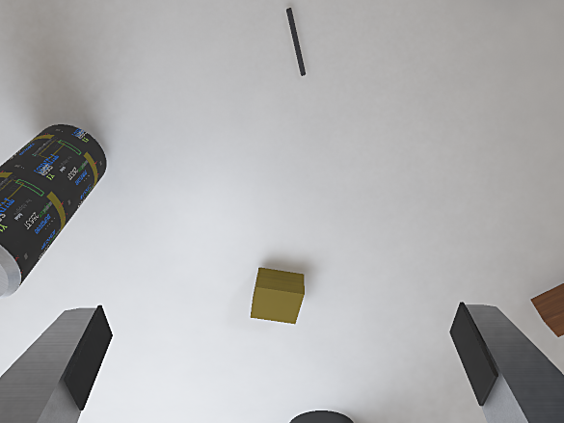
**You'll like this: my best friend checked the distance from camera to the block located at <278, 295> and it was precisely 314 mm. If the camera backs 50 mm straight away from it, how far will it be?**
It works out to 364 mm.

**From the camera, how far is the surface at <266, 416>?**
The camera is 454 mm from the surface at <266, 416>.

